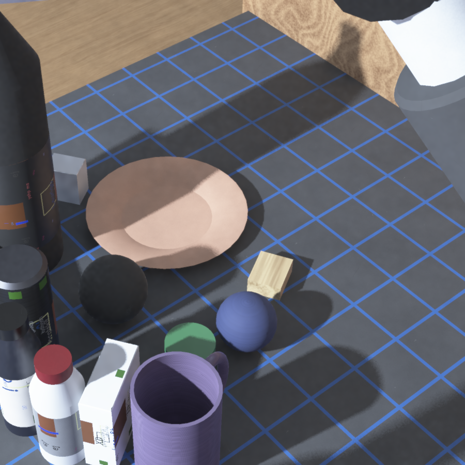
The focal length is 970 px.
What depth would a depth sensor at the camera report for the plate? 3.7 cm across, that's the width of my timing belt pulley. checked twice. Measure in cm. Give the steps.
Actual size ≈ 17.1 cm
Opposite edges: (86, 212), (247, 212)
Size in the image = 247 - 86 = 161 px
Distance from the camera = focal length · actual size / size in the image = 970 · 17.1 / 161 = 103.0 cm
